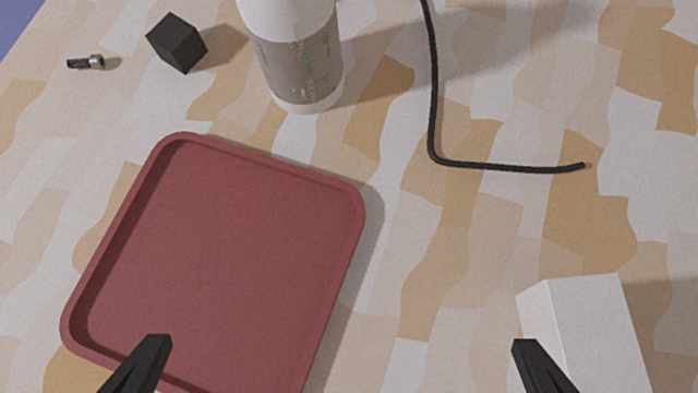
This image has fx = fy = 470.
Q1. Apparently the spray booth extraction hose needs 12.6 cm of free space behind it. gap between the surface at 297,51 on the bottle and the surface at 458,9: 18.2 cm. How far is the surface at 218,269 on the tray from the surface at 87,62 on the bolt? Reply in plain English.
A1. 22.4 cm

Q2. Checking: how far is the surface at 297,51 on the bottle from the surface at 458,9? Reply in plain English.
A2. From what you told me, 18.2 cm.

